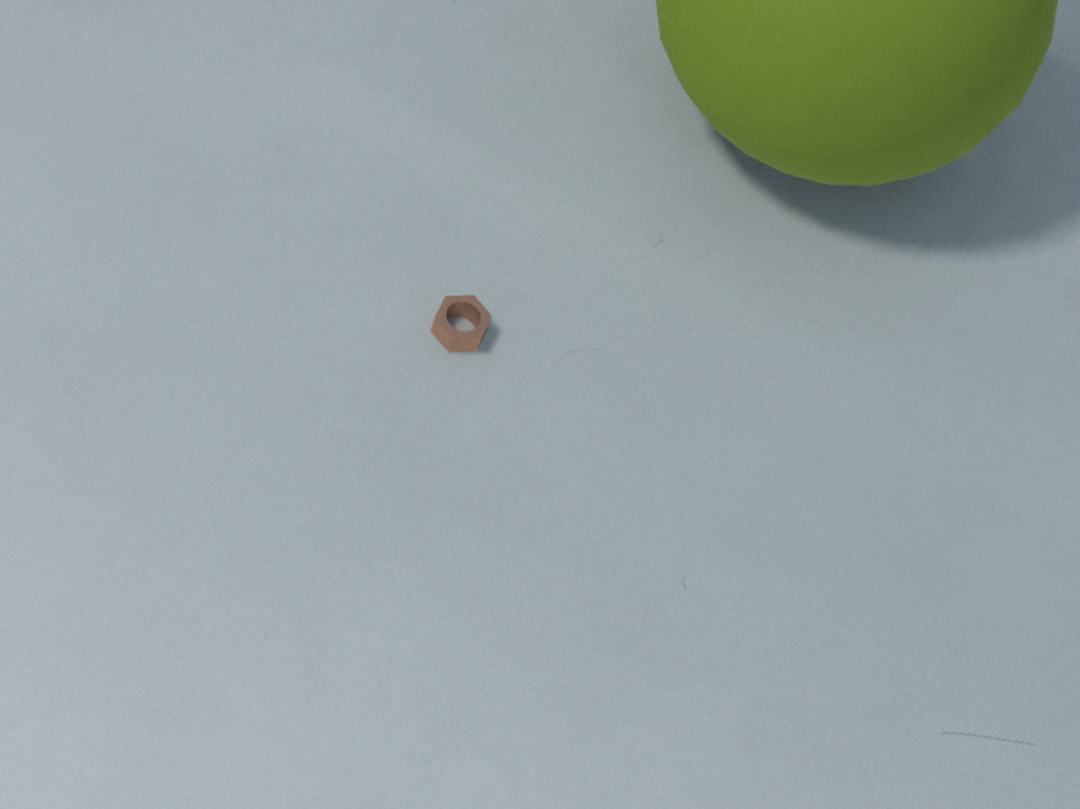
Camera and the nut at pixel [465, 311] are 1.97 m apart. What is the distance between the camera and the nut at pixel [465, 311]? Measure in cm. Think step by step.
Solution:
Distance = 197.0 cm (as stated)
Answer: 197.0 cm
